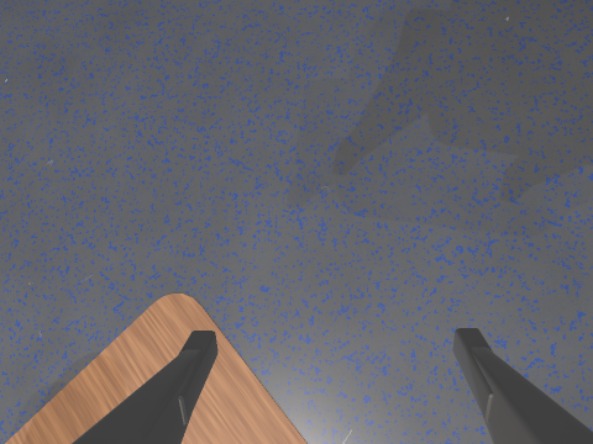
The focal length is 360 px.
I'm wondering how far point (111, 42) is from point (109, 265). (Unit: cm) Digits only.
13.4

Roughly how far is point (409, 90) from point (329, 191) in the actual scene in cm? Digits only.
6.4

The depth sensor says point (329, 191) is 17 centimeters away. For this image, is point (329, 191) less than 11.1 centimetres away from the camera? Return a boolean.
false

